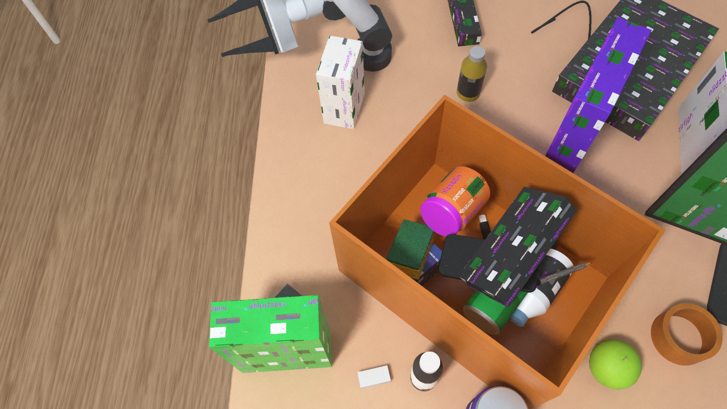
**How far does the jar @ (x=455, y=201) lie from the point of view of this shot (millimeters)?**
Estimated at 933 mm.

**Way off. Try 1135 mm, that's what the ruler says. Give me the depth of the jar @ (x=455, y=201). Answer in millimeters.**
1135 mm.

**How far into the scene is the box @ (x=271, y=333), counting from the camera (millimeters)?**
Depth: 982 mm.

